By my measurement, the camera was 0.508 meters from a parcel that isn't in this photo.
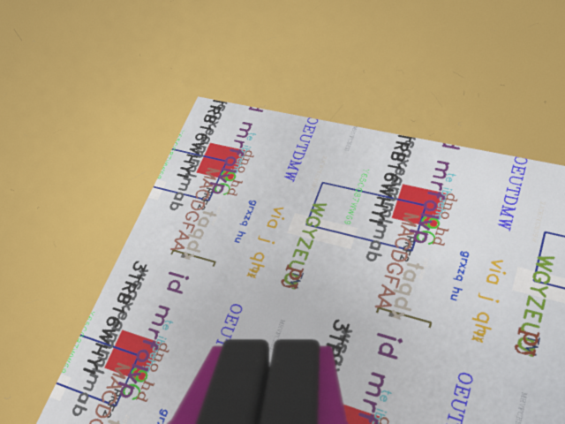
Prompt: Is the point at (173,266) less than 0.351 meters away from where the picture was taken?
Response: yes

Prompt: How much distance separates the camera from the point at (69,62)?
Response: about 0.331 meters

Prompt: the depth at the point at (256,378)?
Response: about 0.1 meters

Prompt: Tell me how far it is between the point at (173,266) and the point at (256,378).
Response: about 0.168 meters

